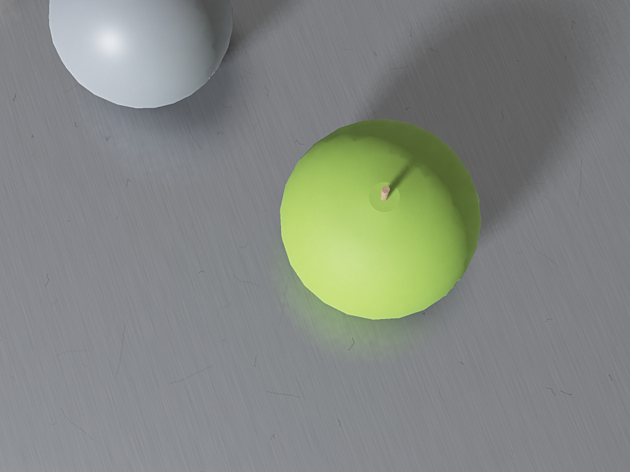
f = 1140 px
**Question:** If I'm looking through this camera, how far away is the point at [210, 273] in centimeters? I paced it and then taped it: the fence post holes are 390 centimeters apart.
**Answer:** Approx. 43.2 centimeters

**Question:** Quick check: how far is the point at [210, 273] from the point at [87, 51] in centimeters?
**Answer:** Approx. 9.5 centimeters

